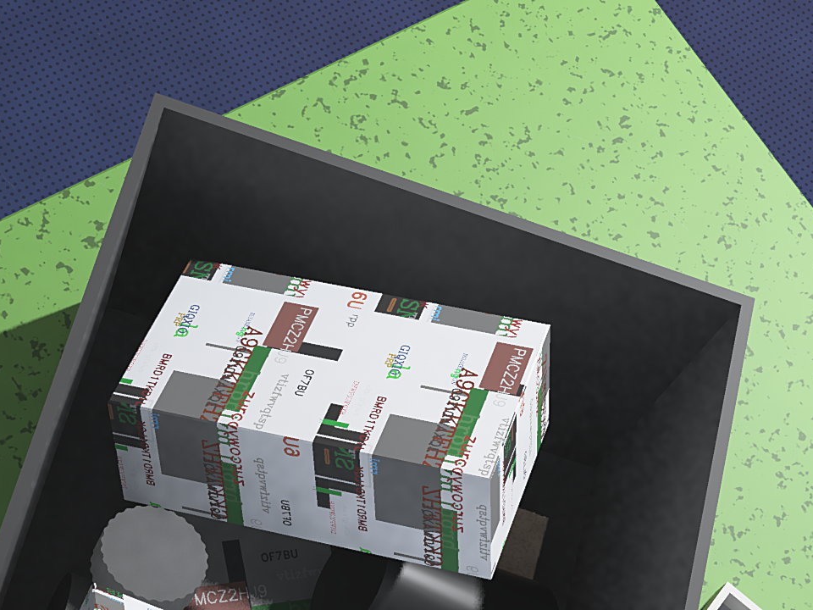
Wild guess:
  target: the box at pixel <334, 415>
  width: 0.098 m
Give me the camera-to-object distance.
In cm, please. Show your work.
Actual size ~ 11.8 cm
Endpoints: (300, 537), (354, 289)
Apparent size = sqrt((354 - 300)**2 + (537 - 289)**2) = 254 px
Focal length ~ 2180 px
Distance from the camera = focal length * actual size / apparent size = 2180 * 11.8 / 254 = 101.3 cm
